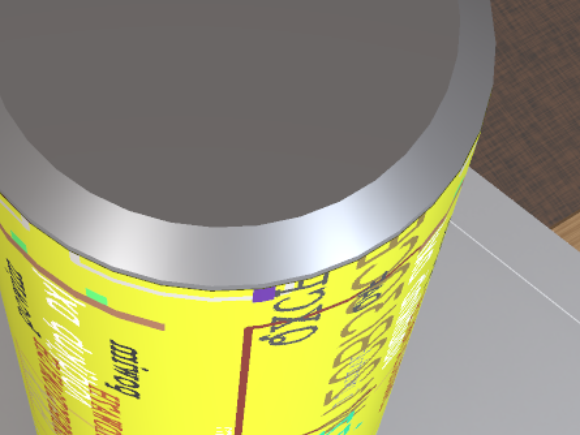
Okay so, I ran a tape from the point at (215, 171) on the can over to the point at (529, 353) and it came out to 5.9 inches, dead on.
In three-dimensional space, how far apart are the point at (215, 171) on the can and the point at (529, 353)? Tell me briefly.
You said it's 5.9 inches.

